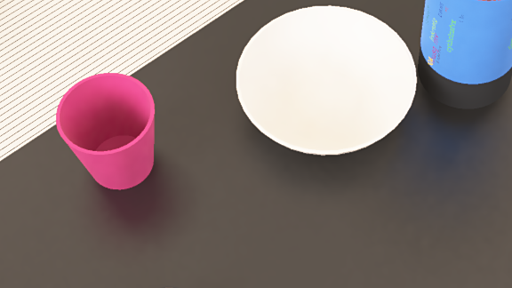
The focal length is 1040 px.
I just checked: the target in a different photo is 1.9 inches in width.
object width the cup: 3 inches
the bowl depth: 38 inches
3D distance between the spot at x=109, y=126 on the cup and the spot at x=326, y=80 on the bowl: 8 inches
